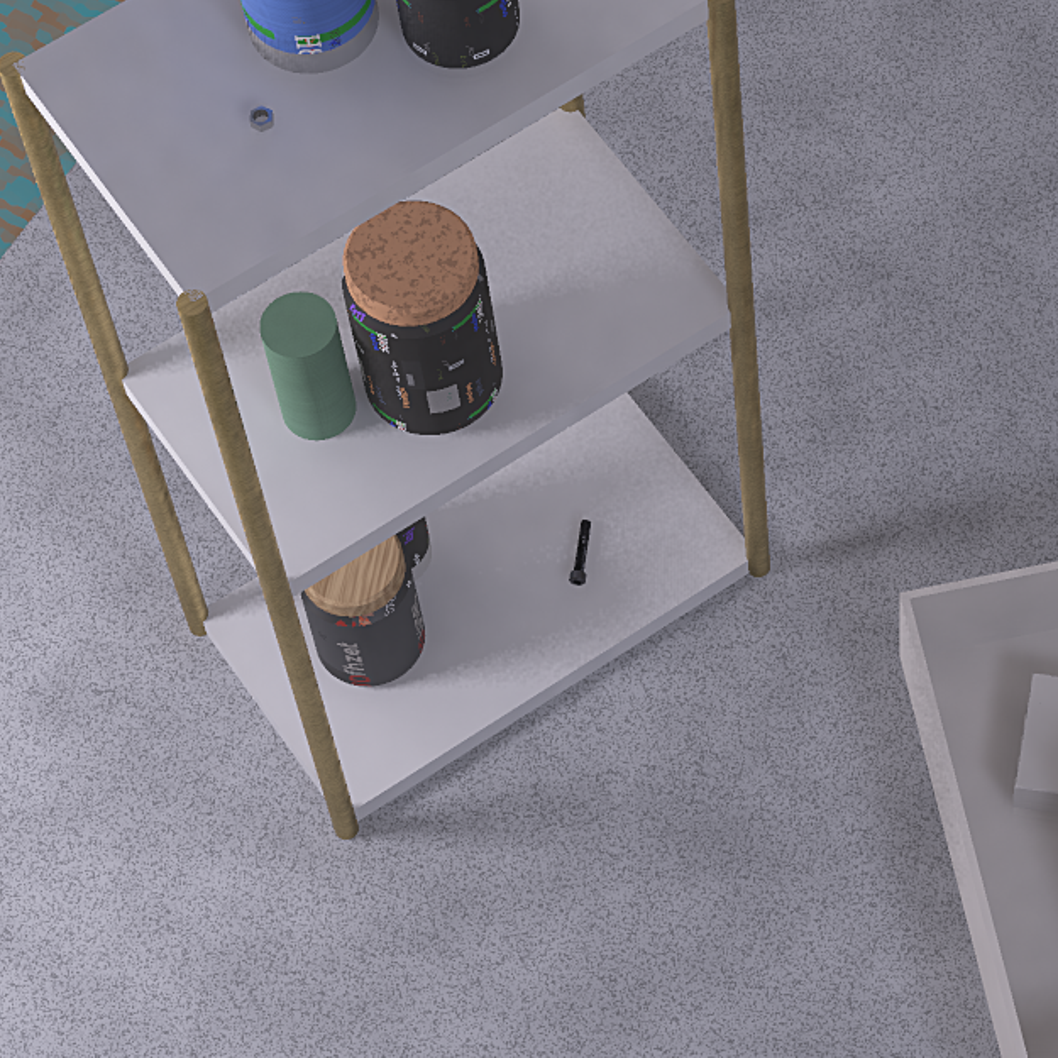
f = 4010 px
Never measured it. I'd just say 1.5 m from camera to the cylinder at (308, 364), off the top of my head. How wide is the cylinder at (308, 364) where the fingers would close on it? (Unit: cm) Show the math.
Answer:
Depth ≈ 194.2 cm
Endpoints: (270, 375), (344, 357)
Apparent size = √((344 - 270)² + (375 - 357)²) = 76 px
Actual size = depth × apparent size / focal length = 194.2 × 76 / 4010 = 3.7 cm
